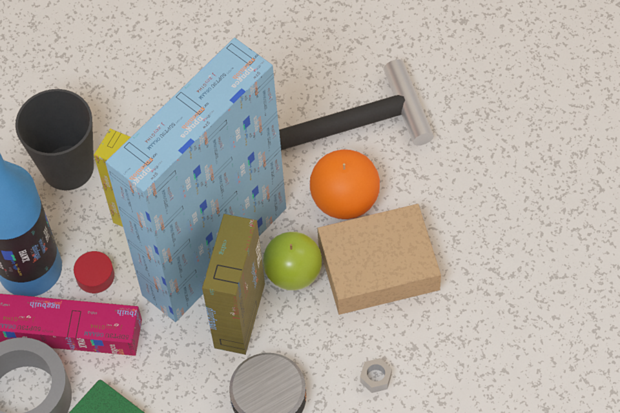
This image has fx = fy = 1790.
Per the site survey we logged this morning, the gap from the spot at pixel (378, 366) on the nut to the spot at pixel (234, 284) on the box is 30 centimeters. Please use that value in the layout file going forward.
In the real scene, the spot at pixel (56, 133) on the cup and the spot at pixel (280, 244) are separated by 44 centimeters, point to point.
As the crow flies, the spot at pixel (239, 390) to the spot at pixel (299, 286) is 20 centimeters.
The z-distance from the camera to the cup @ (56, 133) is 294 centimeters.
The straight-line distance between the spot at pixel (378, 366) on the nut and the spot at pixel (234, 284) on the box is 30 centimeters.
